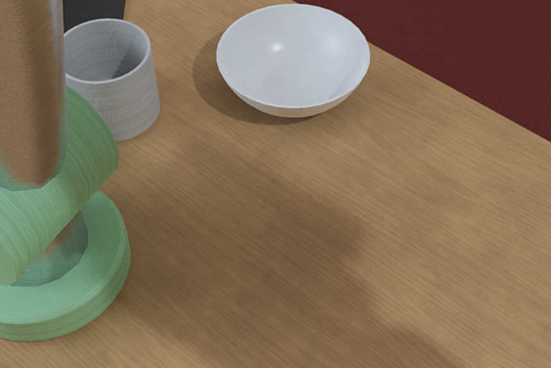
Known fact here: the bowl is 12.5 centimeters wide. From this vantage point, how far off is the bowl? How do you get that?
True span: about 12.5 cm (from the question)
Opposite edges: (217, 60), (369, 60)
Span in pixels = 369 - 217 = 152 px
Focal length: about 850 px
Depth = focal length * true span / span in pixels = 850 * 12.5 / 152 = 69.9 cm
